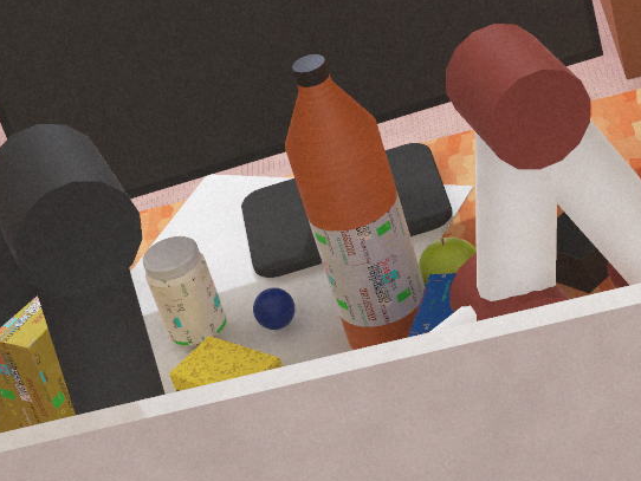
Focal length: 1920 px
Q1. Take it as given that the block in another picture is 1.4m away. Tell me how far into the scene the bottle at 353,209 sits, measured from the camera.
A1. In camera coordinates, the bottle at 353,209 has a depth of 1.77m.

